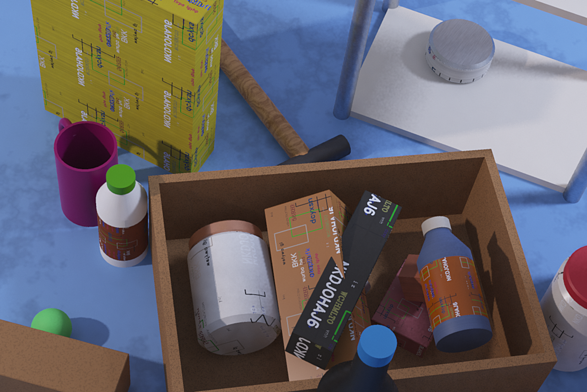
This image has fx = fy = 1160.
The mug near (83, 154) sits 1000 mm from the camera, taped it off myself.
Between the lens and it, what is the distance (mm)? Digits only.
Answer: 1000
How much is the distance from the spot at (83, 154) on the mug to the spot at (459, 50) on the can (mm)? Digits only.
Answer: 375
